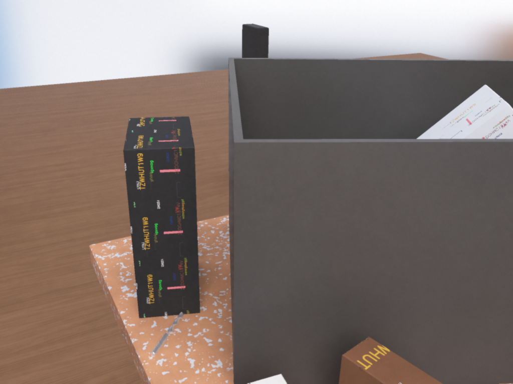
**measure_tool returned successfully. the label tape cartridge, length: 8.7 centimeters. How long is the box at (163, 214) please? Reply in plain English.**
The true length of the box at (163, 214), not its pixel size, is 19.8 centimeters.

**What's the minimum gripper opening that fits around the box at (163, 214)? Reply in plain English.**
Edge to edge, the box at (163, 214) spans 6 centimeters.

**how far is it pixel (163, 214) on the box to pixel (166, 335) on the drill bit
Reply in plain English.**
The direct distance between pixel (163, 214) on the box and pixel (166, 335) on the drill bit works out to 11.6 centimeters.

